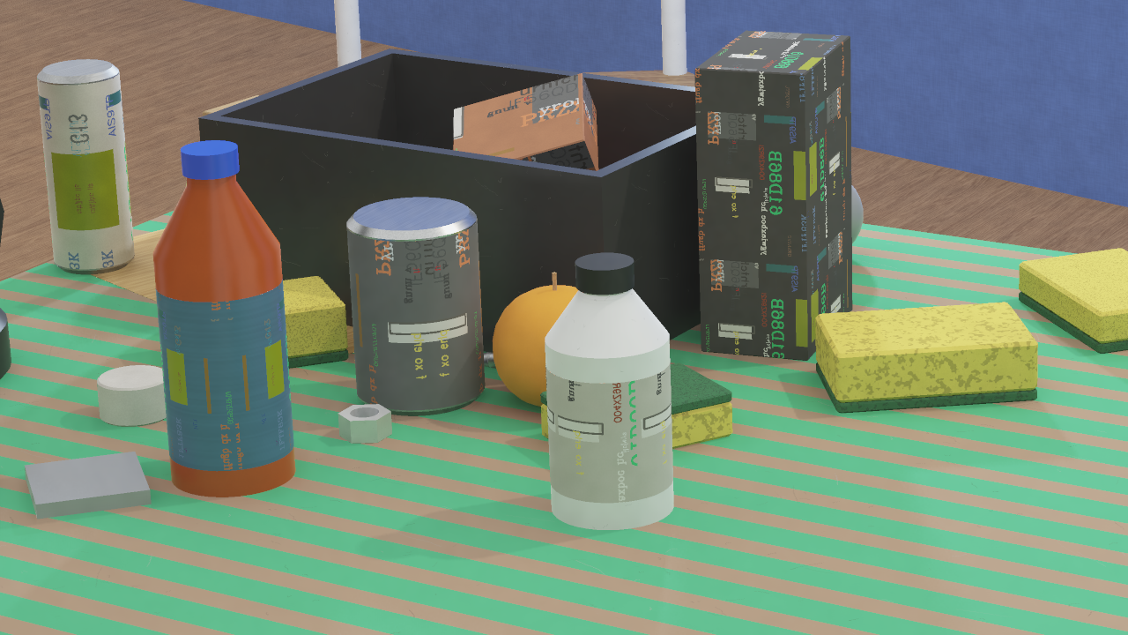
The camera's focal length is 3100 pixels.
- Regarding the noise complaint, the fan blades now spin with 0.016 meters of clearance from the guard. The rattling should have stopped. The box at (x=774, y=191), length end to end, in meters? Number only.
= 0.2
